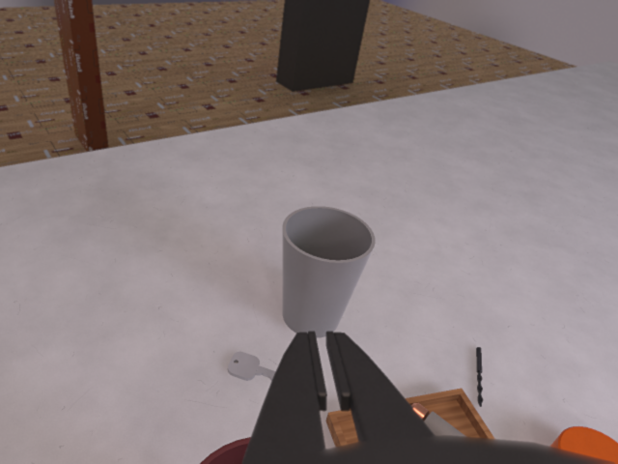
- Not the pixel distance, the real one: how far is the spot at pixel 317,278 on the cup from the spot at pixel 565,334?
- approx. 283 mm
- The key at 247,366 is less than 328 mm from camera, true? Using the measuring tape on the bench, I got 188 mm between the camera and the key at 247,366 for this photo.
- yes
